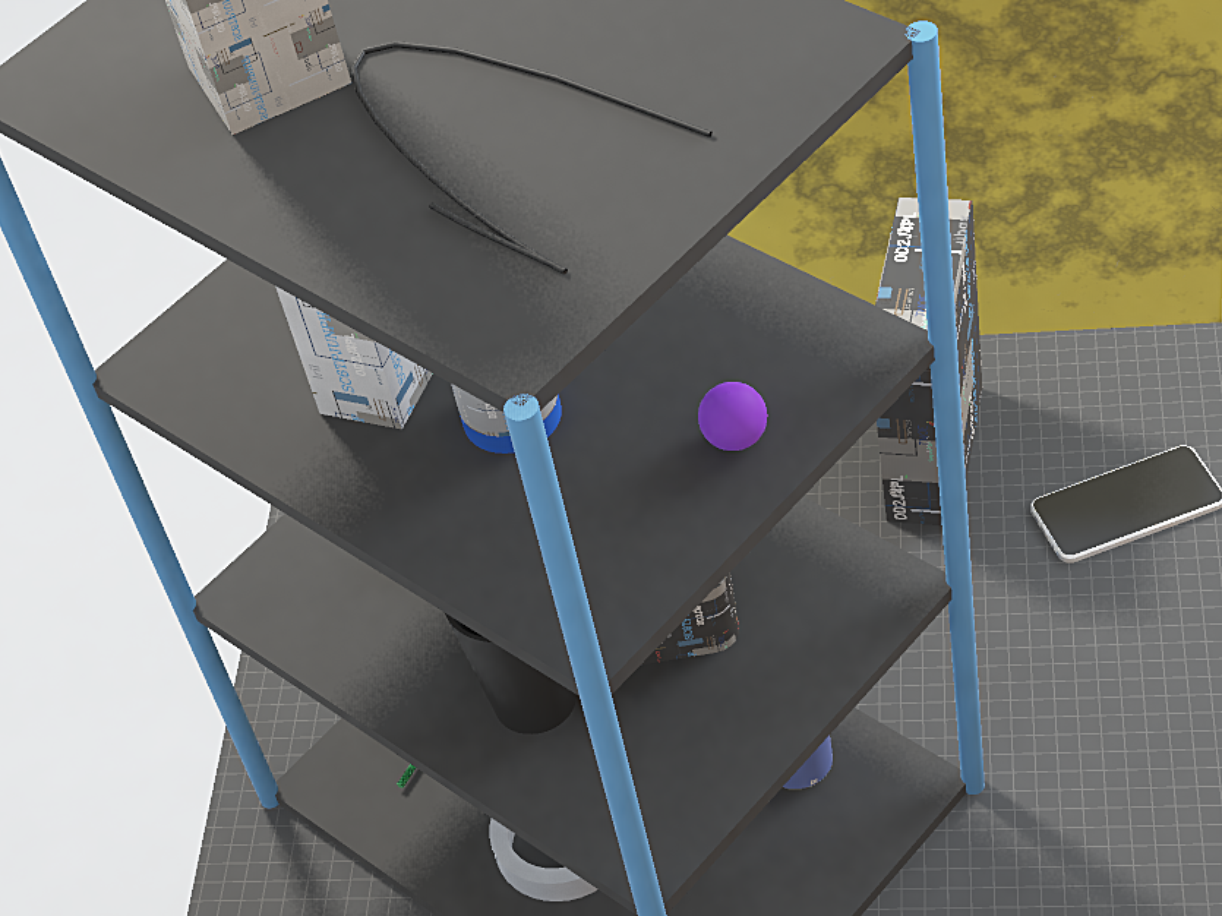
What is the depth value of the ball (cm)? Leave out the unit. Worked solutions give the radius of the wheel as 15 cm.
143
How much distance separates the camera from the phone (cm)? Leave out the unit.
199
